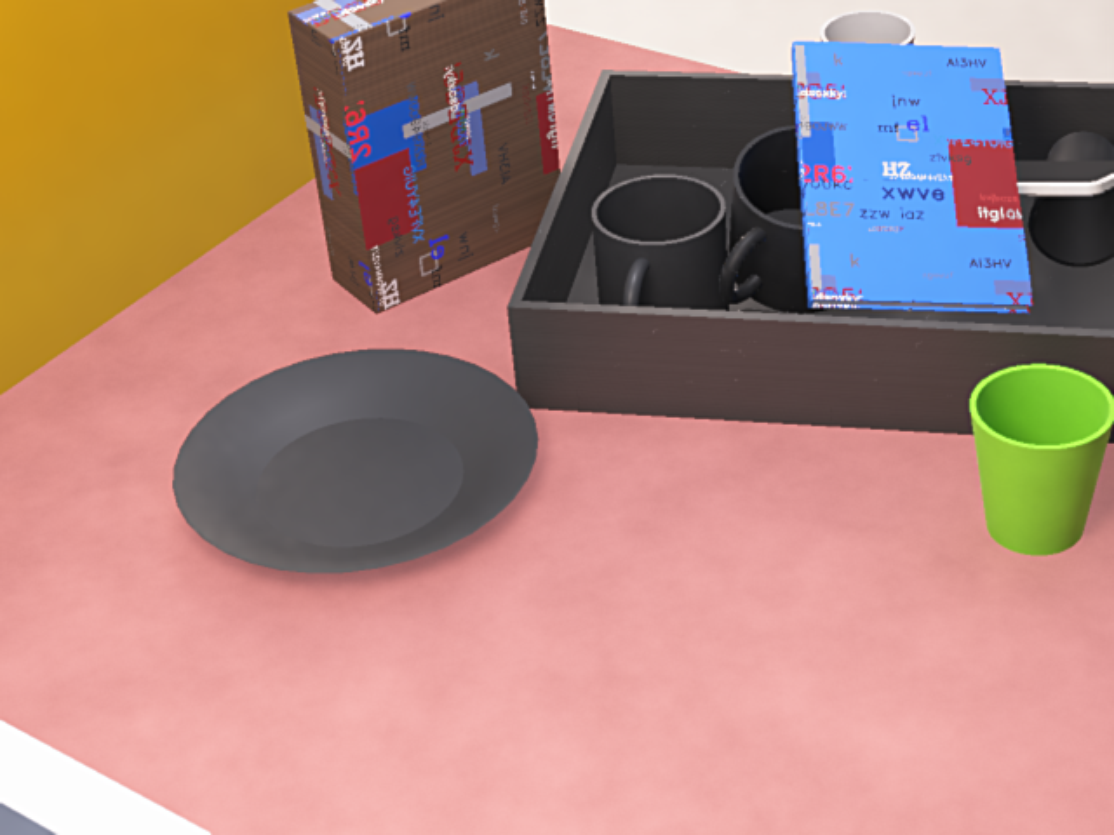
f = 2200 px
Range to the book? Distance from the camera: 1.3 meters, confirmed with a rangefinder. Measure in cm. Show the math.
Depth = 130.0 cm (as stated)
There's nothing to calculate: the depth is 130.0 cm.
